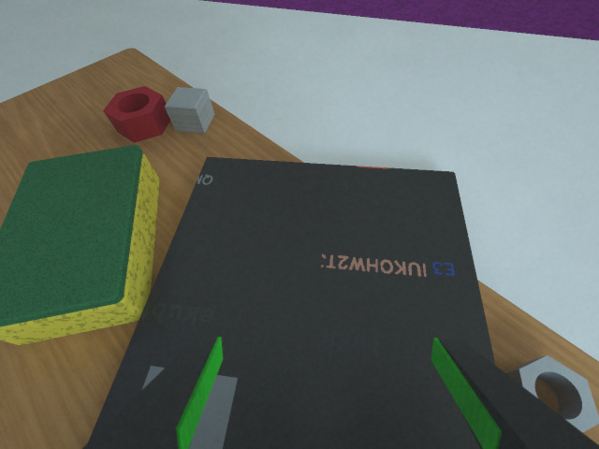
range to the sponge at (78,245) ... 0.148 meters
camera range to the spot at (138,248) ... 0.161 meters
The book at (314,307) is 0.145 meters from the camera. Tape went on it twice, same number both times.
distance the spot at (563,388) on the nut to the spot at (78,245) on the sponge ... 0.227 meters
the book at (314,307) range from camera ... 0.145 meters
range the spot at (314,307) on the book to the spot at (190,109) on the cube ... 0.168 meters
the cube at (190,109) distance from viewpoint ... 0.22 meters
